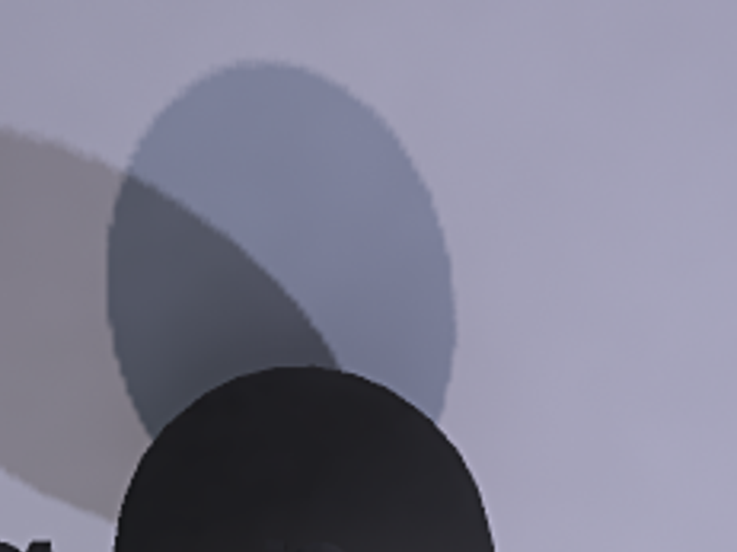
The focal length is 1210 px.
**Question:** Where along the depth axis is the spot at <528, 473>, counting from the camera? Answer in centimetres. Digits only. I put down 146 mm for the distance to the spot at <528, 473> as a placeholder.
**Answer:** 25.5

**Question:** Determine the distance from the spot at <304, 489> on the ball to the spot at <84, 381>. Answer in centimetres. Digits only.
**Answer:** 7.2

